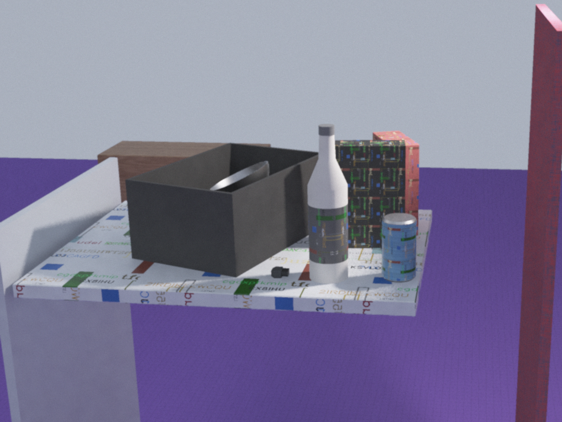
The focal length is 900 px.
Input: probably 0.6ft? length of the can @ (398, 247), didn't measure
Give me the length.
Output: Approximately 0.4ft
